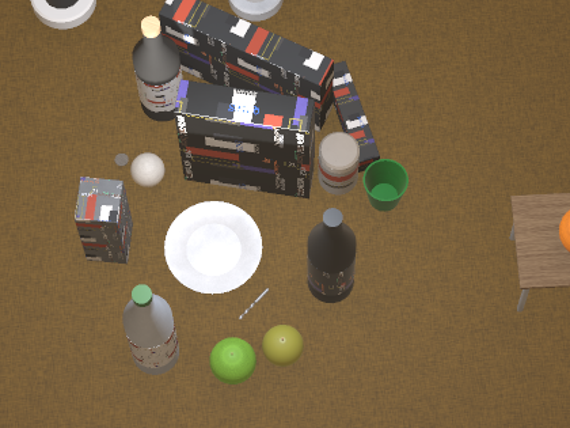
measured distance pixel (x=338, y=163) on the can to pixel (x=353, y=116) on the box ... 0.14 m
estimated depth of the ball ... 3.34 m
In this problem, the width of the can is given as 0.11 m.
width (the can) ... 0.11 m
